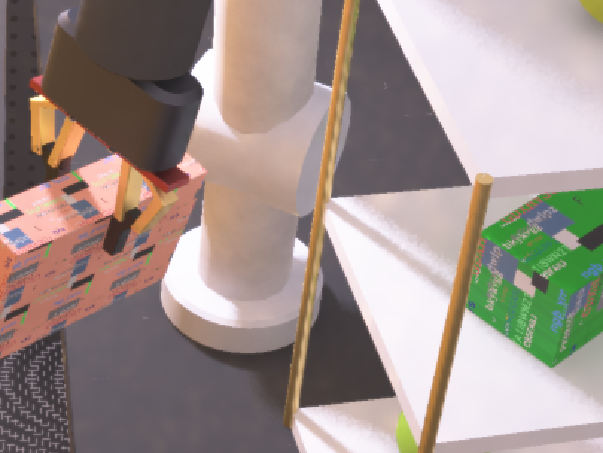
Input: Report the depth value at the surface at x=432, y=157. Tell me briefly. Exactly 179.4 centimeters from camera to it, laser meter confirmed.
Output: You said it's 179.4 centimeters.
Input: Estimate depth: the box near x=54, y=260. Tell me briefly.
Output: That's 118.4 centimeters.
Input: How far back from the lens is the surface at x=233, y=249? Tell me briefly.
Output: The camera is 153.6 centimeters from the surface at x=233, y=249.
